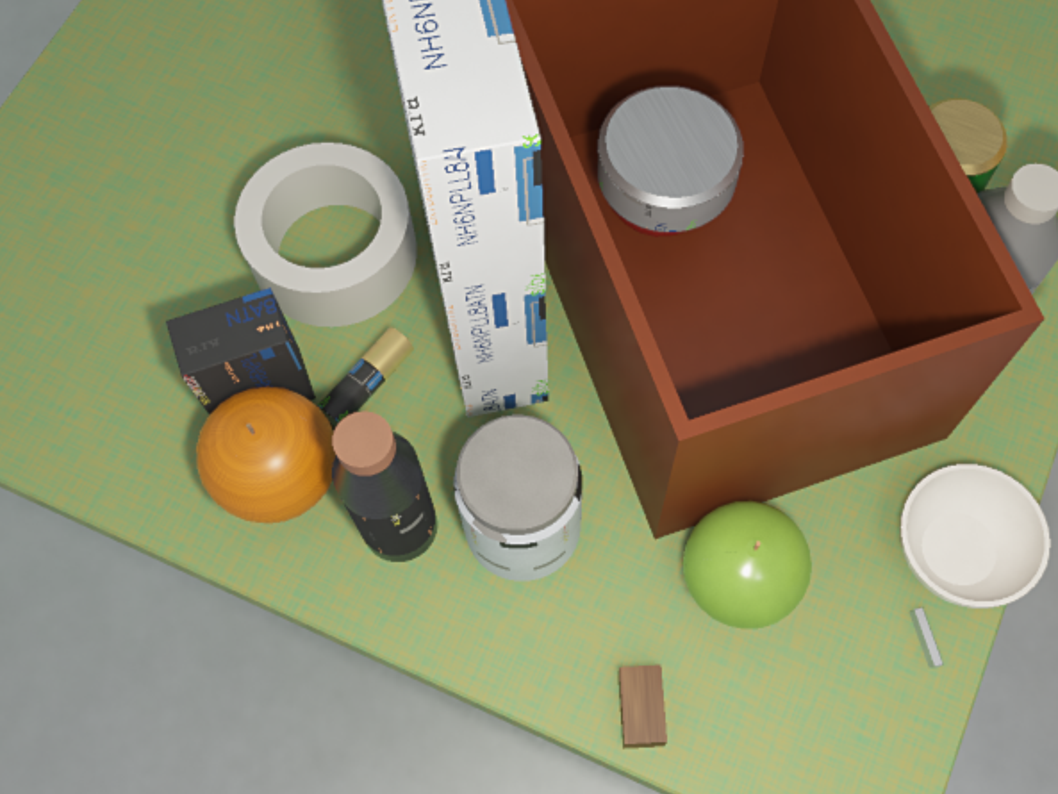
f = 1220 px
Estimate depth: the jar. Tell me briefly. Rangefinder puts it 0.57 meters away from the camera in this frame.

0.57 meters.

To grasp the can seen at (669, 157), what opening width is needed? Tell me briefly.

0.073 meters wide.

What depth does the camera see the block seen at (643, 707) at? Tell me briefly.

0.609 meters.

